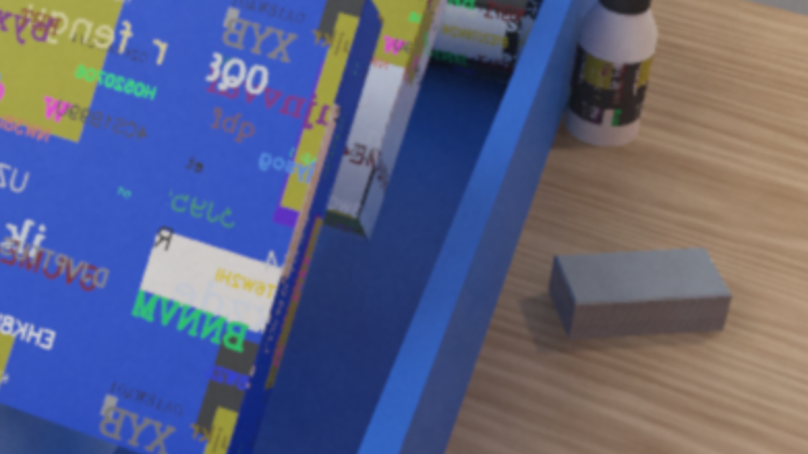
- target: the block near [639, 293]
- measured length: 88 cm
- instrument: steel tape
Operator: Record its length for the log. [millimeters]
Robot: About 88mm, going by the photo. Is 88 cm a typo?
